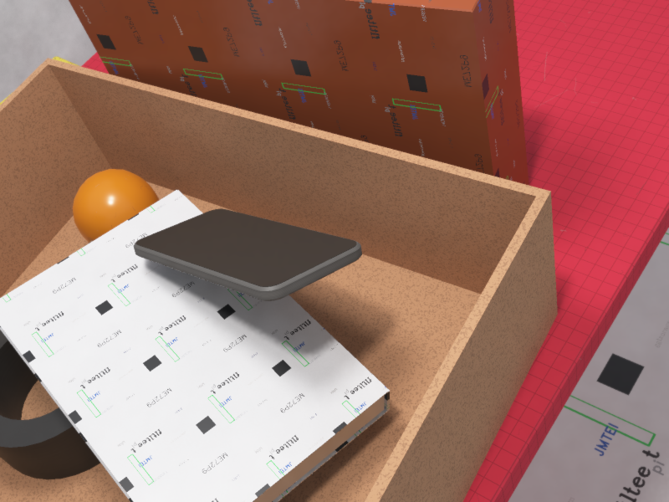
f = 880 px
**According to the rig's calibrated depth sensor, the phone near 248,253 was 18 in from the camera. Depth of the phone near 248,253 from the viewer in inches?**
18

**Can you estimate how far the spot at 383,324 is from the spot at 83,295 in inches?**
7

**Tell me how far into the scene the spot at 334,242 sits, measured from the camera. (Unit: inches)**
17.8

